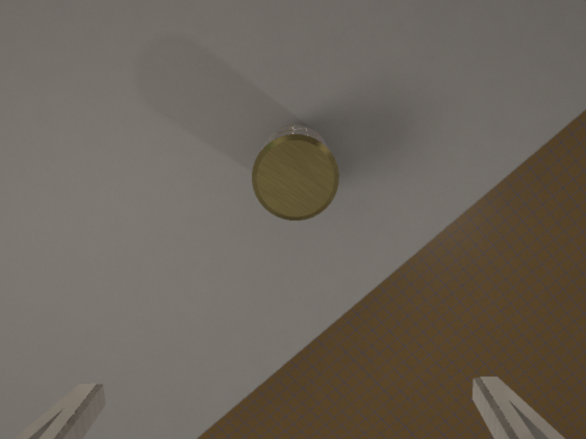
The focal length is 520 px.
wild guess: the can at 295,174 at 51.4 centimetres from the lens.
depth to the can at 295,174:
39 centimetres
